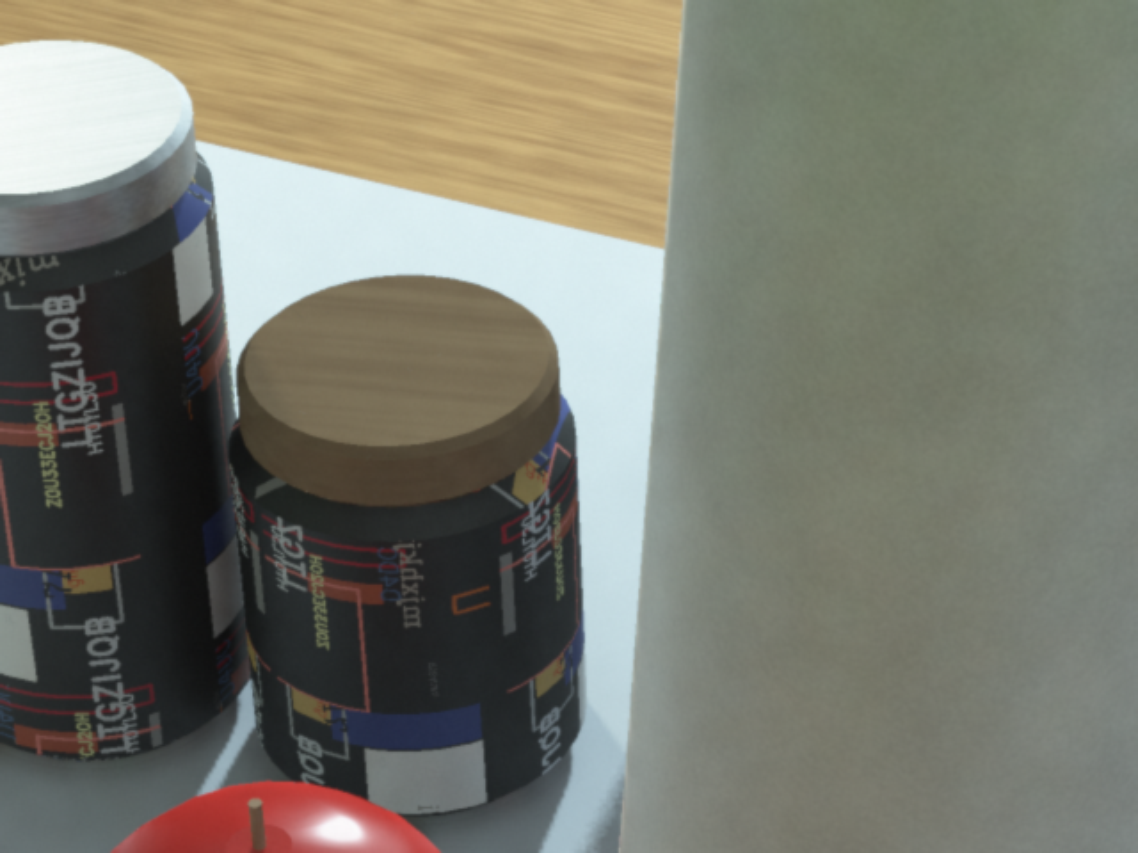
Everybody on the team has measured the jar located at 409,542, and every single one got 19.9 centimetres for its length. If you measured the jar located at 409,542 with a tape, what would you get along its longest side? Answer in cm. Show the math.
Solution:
Physical span ≈ 19.9 cm (as stated)
Answer: 19.9 cm
